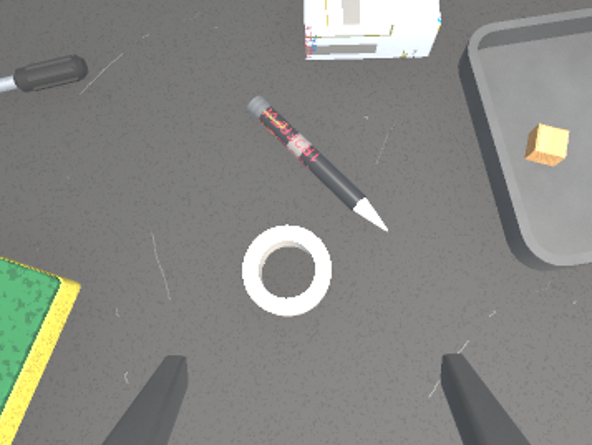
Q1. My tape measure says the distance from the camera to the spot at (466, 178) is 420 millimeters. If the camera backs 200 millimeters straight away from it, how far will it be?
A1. Going by the figure you gave, it's 620 millimeters.

